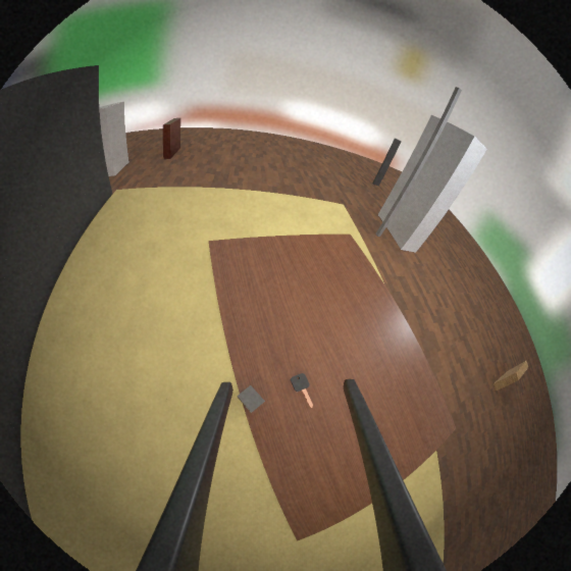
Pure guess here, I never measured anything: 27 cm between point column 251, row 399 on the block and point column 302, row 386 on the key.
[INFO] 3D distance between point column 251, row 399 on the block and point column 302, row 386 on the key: 8 cm
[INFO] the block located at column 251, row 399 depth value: 25 cm
